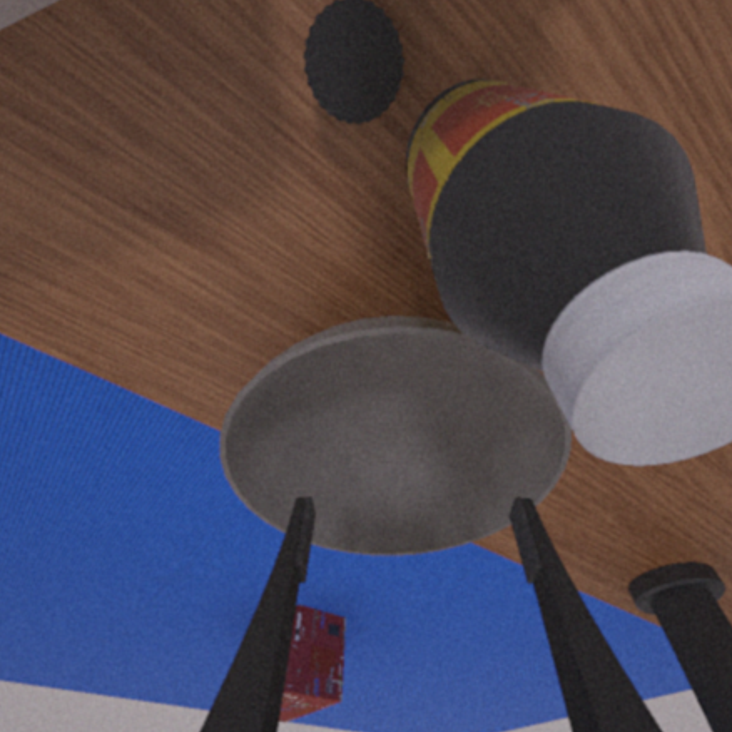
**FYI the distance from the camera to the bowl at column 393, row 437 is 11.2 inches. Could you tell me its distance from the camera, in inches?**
It's 11.2 inches away.

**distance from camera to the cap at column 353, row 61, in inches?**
Depth: 5.7 inches.

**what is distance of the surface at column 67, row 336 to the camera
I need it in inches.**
It's 9.5 inches away.

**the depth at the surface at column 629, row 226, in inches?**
Depth: 2.4 inches.

